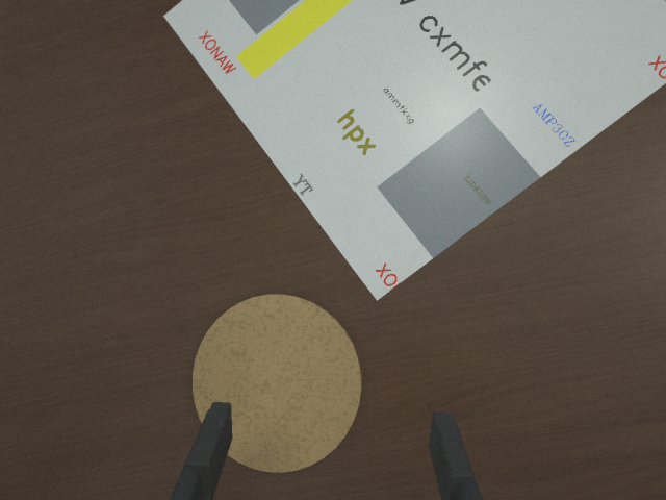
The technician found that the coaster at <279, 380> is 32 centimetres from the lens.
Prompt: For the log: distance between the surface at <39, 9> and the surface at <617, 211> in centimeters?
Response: 45.5

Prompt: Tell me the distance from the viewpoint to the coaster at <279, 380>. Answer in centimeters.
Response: 32

